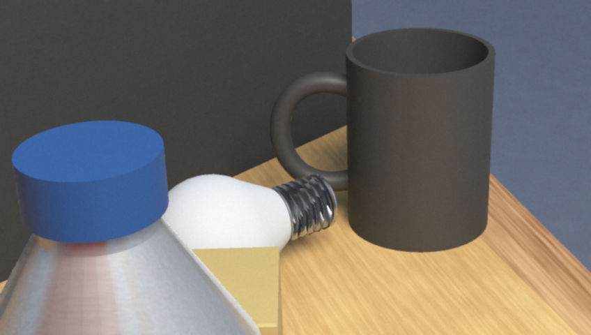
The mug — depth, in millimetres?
482
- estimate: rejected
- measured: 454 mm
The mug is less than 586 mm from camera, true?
yes
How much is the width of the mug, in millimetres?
97
